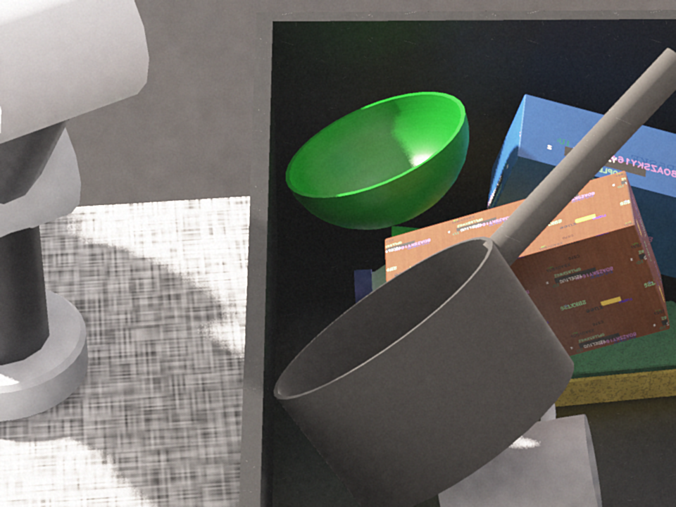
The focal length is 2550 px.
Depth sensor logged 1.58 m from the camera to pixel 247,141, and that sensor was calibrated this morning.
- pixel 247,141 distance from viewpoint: 1.58 m
